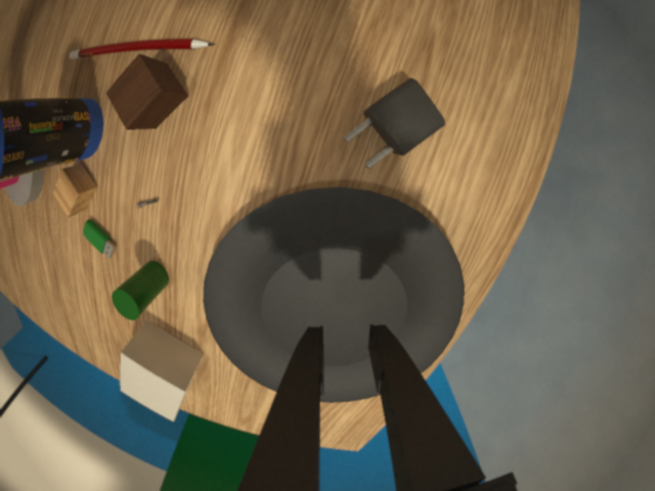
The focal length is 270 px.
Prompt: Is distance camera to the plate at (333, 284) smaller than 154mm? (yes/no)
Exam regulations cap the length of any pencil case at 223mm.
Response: No

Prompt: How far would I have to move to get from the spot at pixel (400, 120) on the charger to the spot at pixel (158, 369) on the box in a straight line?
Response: Roughly 248mm.

